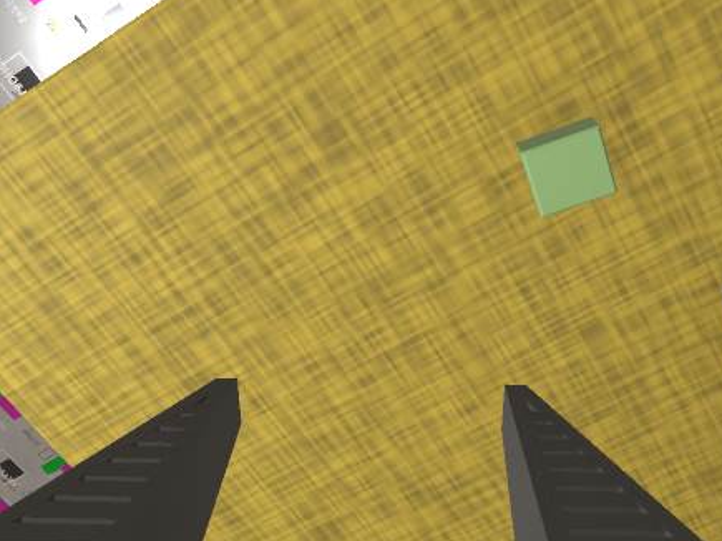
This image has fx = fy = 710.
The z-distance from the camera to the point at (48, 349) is 456 mm.
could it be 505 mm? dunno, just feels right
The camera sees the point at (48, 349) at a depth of 456 mm.
